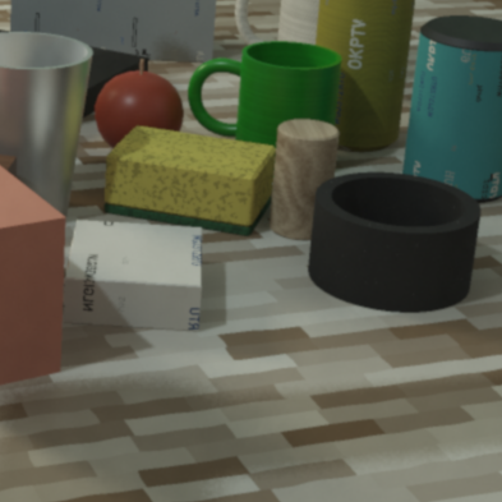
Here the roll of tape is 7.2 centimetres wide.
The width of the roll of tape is 7.2 centimetres.
